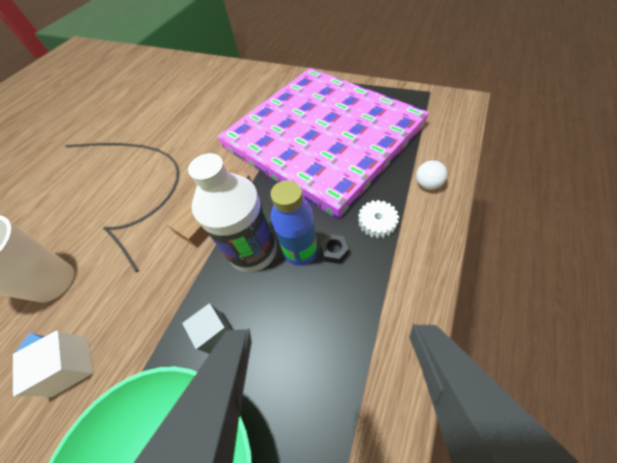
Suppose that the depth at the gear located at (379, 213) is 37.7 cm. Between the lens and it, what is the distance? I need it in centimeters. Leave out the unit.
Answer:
37.7
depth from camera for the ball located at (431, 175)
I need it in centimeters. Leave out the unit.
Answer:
37.7
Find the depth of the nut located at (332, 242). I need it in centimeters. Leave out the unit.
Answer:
36.4
